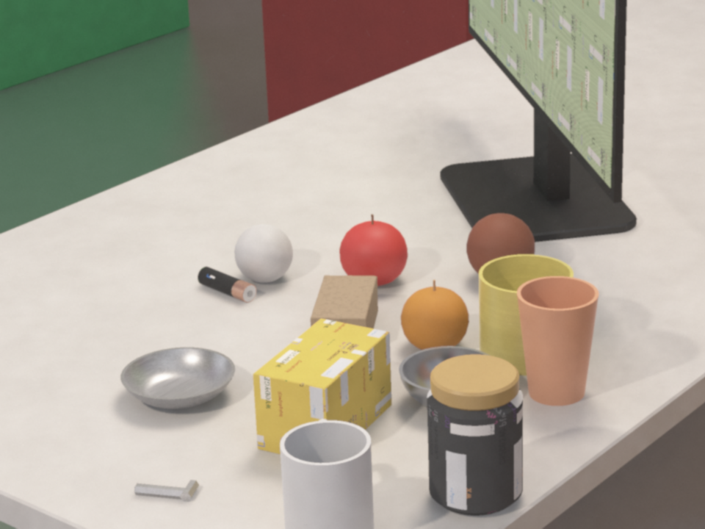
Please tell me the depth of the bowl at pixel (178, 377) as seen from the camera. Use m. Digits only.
1.61
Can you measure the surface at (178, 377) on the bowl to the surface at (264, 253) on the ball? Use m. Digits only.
0.2
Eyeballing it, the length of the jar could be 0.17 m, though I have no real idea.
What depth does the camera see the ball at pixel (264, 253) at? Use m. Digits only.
1.77
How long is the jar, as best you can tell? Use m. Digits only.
0.12
